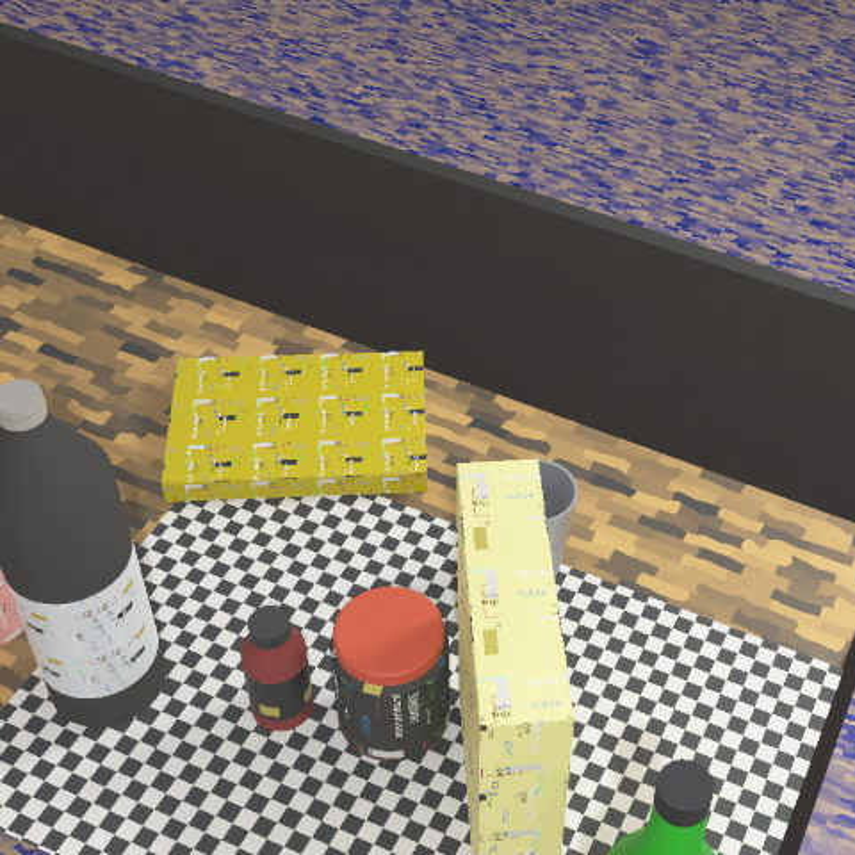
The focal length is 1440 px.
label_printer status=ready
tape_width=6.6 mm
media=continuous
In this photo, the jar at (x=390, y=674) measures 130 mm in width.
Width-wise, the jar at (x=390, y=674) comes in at 130 mm.
